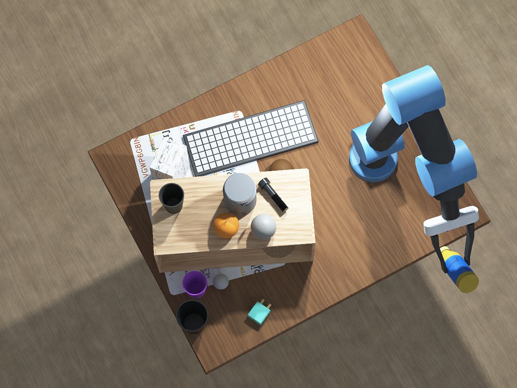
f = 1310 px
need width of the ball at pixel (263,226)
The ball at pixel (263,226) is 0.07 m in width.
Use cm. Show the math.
Real size ~ 7.0 cm (as stated)
No estimate is needed, so the answer is 7.0 cm.
